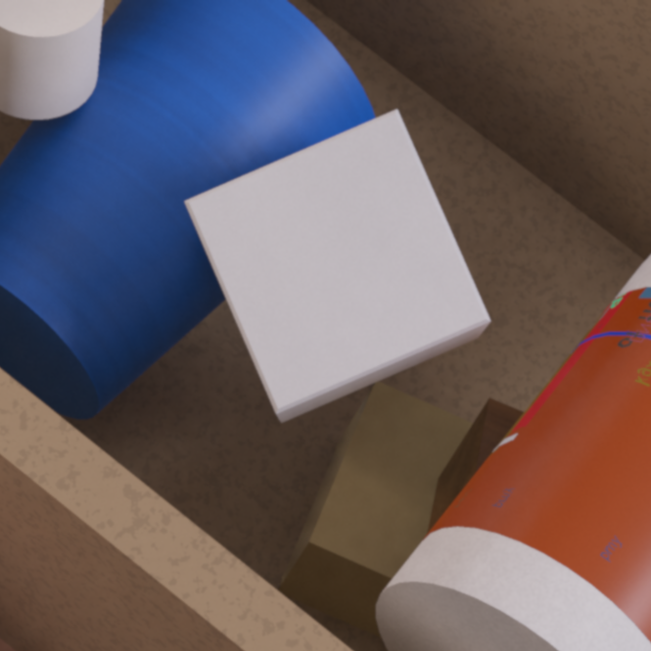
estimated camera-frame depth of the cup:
0.543 m
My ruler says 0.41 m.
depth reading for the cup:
0.41 m
